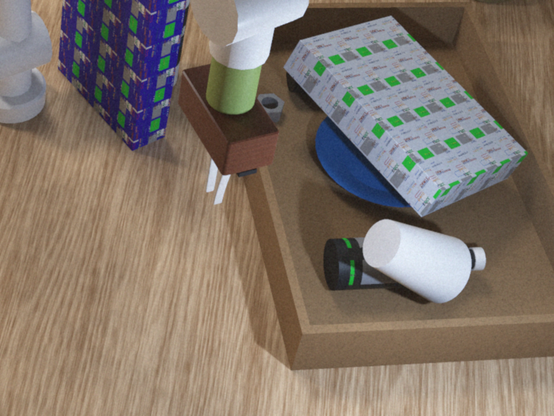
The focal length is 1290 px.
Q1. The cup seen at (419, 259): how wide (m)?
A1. 0.07

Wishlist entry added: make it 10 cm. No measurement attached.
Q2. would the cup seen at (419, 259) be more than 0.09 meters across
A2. no

